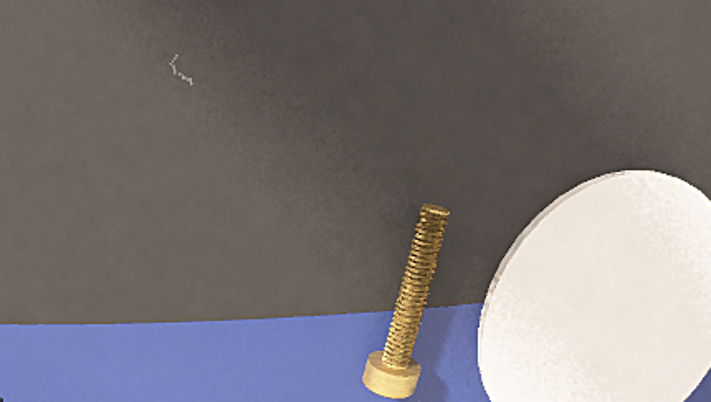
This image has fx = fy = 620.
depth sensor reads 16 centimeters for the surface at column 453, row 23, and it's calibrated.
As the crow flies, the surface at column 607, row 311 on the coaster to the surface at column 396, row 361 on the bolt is 7 centimeters.
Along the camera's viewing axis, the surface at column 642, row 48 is 16.8 centimeters out.
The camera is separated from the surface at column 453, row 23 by 16 centimeters.
